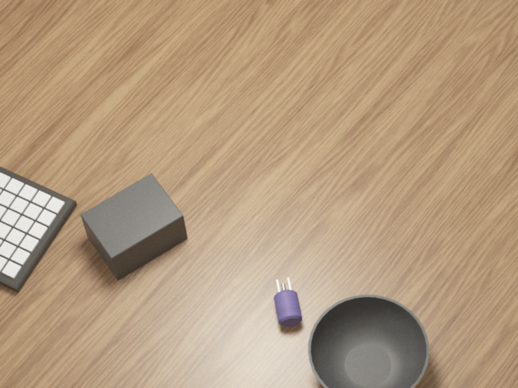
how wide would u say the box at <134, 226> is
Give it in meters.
0.1 metres.
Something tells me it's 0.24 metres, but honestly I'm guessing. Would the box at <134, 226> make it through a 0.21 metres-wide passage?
Yes.
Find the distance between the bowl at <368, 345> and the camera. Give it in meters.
1.66 metres.
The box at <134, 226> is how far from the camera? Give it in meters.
1.69 metres.
